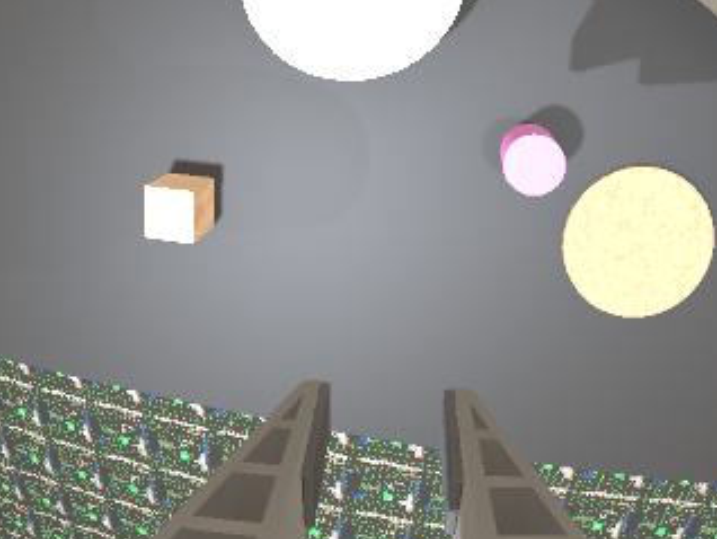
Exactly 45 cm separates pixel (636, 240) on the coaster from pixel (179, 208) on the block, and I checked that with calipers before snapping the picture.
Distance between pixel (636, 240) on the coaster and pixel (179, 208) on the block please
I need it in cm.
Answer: 45 cm
